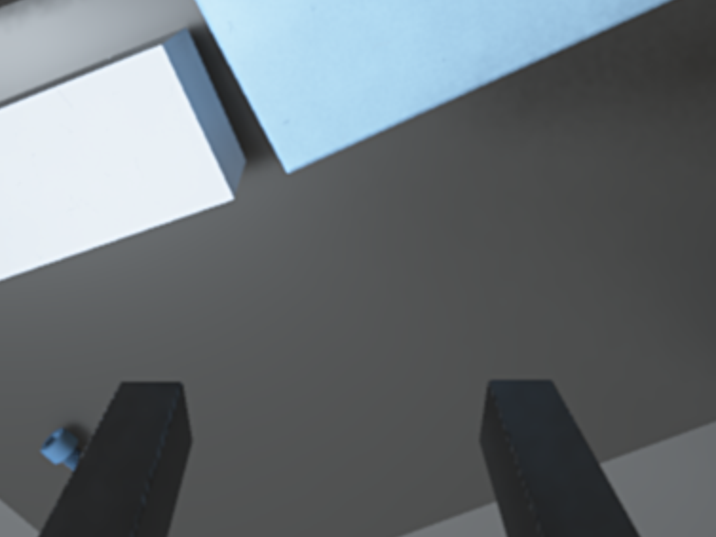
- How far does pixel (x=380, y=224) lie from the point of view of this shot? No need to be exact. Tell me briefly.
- Looks like 21 cm.
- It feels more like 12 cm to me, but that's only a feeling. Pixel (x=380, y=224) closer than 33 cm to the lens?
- Yes
